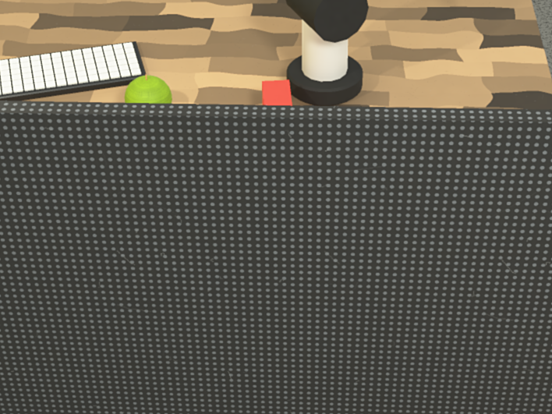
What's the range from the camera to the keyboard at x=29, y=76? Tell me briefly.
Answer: The keyboard at x=29, y=76 sits 2.02 meters from the camera.
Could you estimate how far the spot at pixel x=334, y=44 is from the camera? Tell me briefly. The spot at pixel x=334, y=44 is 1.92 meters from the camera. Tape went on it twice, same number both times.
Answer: The spot at pixel x=334, y=44 has a depth from the camera of 1.92 meters.
